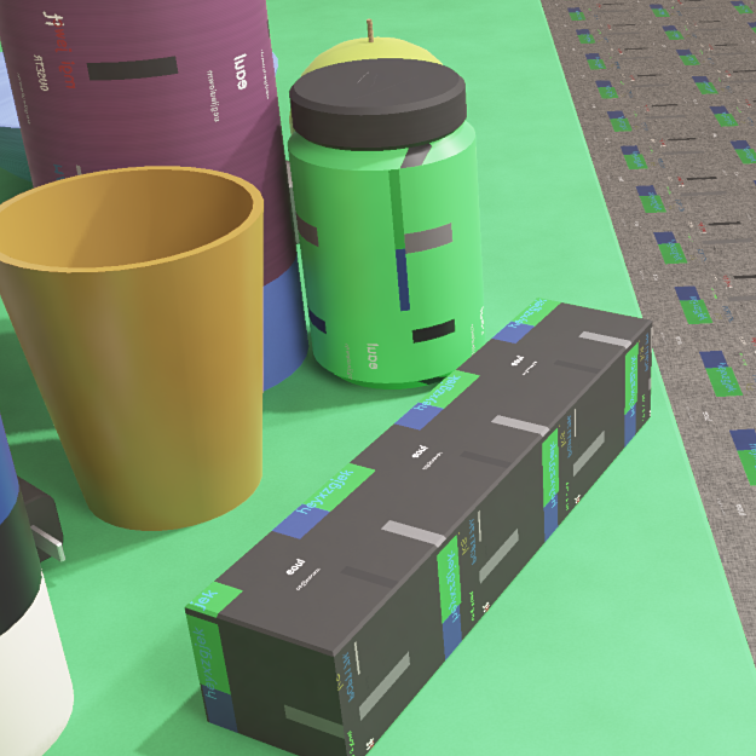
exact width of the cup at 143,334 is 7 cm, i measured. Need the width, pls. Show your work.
Physical span = 7.0 cm (from the question)
So the width is 7.0 cm.
